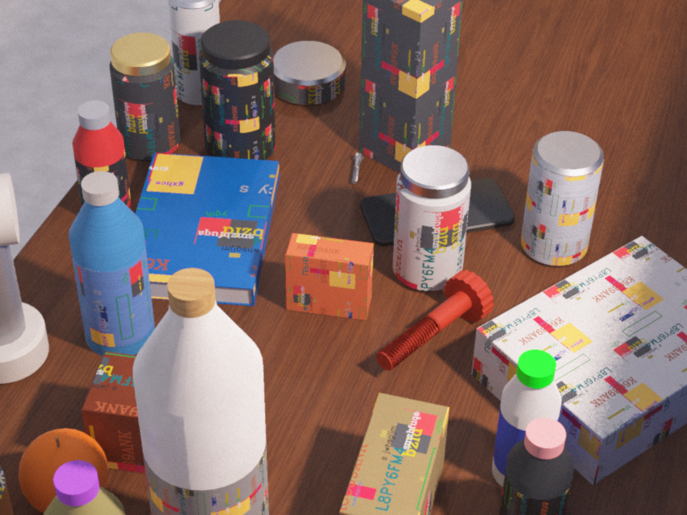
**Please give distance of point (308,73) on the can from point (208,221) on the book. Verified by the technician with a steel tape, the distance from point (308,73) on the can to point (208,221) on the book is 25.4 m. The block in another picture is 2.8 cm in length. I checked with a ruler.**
That 25.4 m doesn't fit this picture. I'd estimate 25.4 cm.

